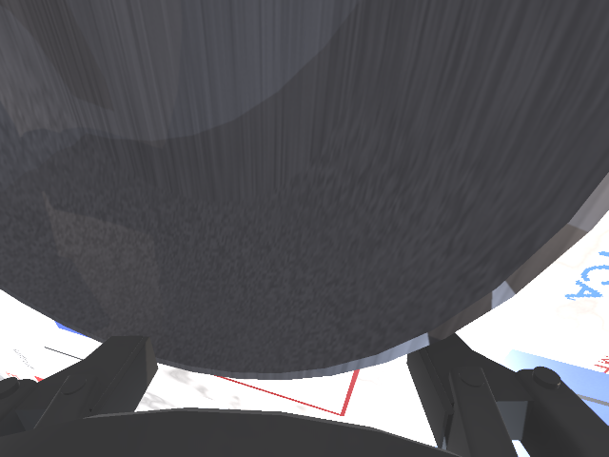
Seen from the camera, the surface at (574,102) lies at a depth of 4.1 cm.
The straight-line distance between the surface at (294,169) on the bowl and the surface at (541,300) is 8.3 cm.
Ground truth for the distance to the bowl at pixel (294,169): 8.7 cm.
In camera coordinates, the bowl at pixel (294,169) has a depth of 8.7 cm.
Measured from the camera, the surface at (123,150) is 9.9 cm away.
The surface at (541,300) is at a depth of 9.4 cm.
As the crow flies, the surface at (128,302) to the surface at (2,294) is 15 cm.
